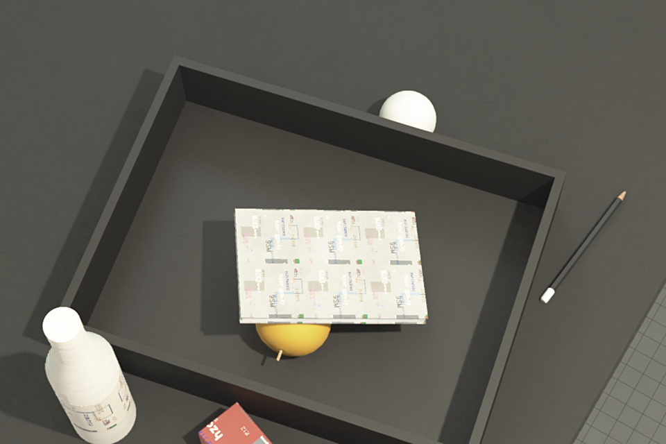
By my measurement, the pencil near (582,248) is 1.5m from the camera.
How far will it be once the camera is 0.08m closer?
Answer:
That comes to 1.42m.
